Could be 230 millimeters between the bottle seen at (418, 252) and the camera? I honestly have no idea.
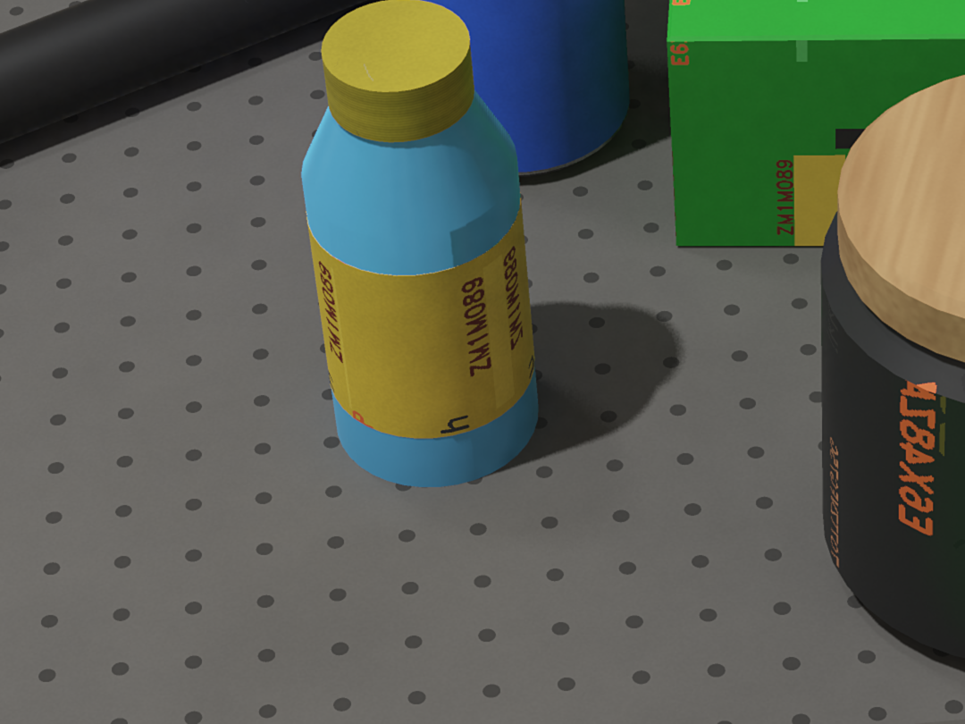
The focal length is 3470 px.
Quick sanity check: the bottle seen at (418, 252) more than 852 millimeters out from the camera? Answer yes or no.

no

